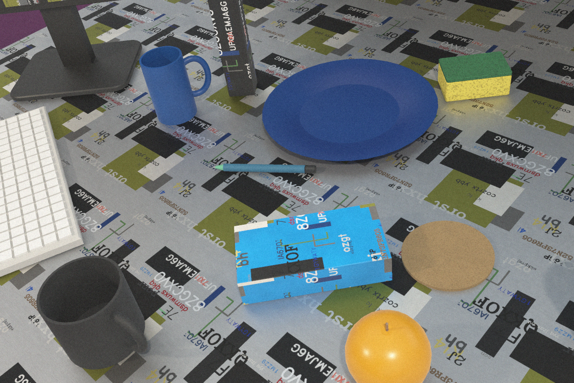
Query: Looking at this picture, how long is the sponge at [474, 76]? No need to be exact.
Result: 0.11 m
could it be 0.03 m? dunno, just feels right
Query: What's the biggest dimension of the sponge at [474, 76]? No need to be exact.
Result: 0.11 m
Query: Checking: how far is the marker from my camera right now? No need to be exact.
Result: 0.84 m
